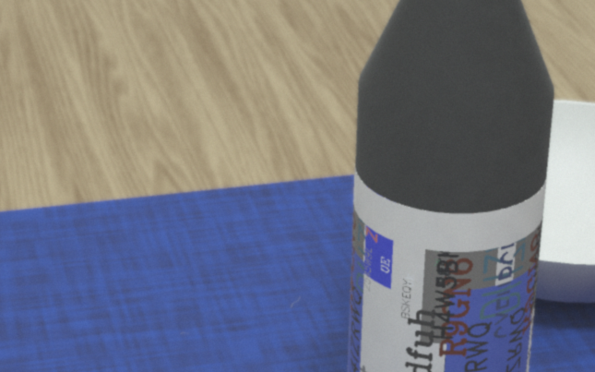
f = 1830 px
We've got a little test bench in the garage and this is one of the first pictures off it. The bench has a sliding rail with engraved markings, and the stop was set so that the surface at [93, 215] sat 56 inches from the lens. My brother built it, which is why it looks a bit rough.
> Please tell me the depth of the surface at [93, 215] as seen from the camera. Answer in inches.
56 inches
